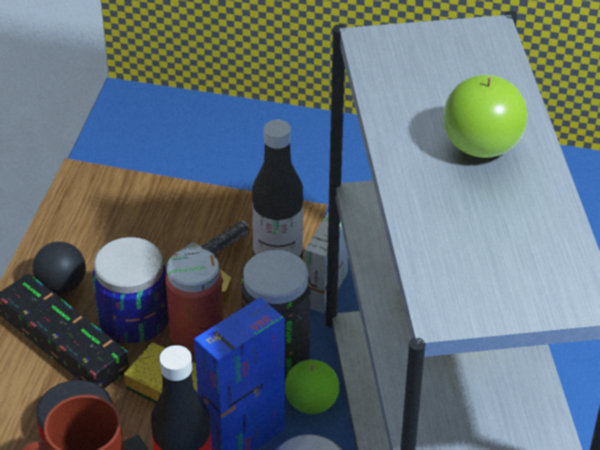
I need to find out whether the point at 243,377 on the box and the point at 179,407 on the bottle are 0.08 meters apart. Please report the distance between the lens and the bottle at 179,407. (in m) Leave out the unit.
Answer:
1.56
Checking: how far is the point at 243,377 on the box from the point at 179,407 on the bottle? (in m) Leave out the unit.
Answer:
0.1
